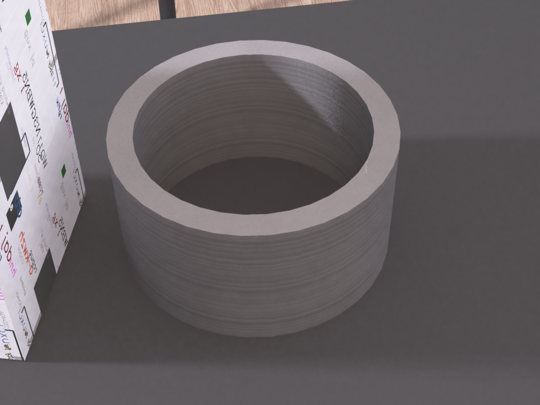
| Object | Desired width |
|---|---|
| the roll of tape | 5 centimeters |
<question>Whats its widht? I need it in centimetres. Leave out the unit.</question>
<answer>8.8</answer>
